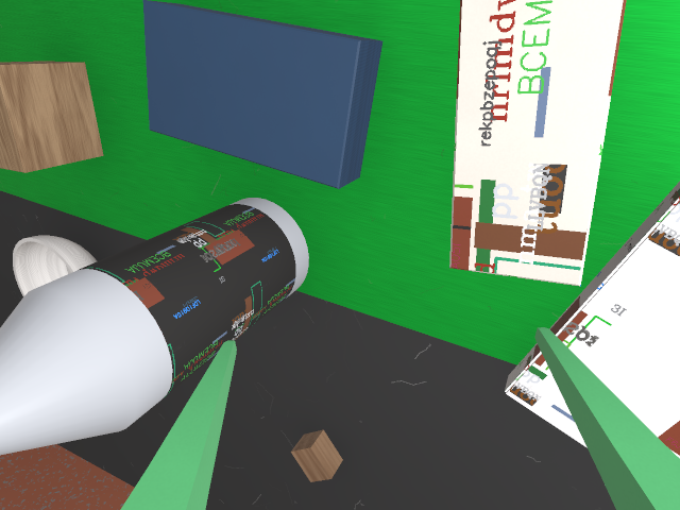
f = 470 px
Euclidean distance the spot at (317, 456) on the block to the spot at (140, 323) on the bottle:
19 centimeters.
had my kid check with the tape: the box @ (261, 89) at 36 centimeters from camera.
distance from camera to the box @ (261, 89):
36 centimeters.
